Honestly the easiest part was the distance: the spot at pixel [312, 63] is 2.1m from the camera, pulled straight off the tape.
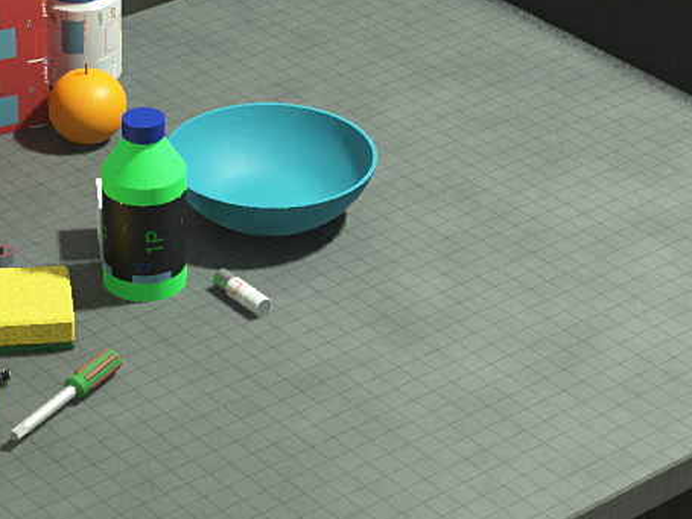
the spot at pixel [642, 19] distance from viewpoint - 2.09m
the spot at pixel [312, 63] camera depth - 2.1m
